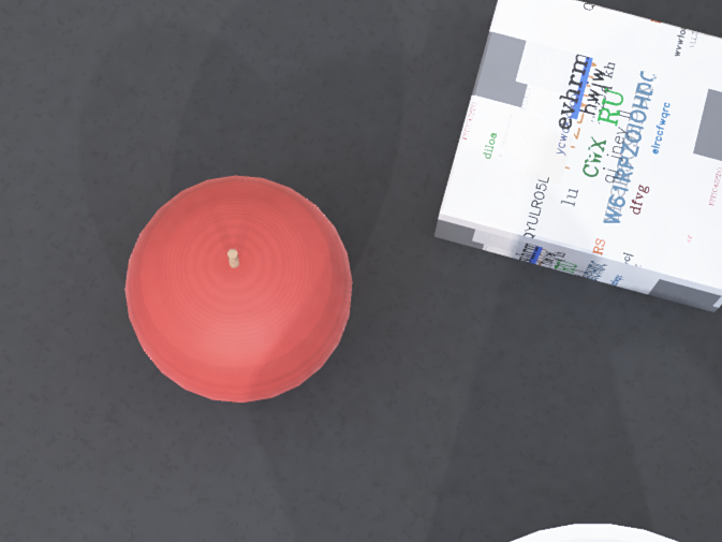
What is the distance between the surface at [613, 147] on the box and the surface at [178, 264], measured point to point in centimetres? 12.7 cm
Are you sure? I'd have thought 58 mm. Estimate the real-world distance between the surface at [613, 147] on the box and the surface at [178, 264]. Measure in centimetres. 12.7 cm
